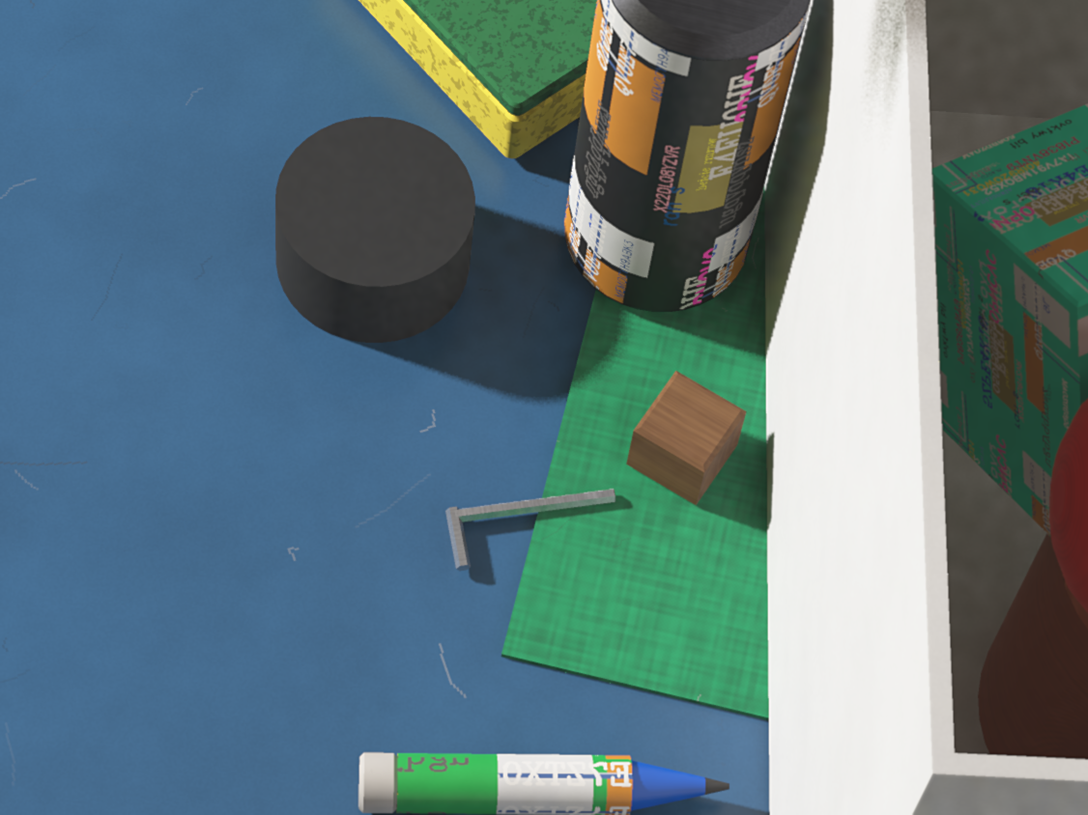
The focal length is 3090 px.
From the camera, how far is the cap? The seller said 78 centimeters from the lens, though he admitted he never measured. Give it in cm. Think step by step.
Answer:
Actual span ≈ 5.4 cm
Opposite edges: (275, 229), (472, 229)
Span in pixels = 472 - 275 = 197 px
Distance from the camera = focal length × actual span / span in pixels = 3090 × 5.4 / 197 = 84.7 cm
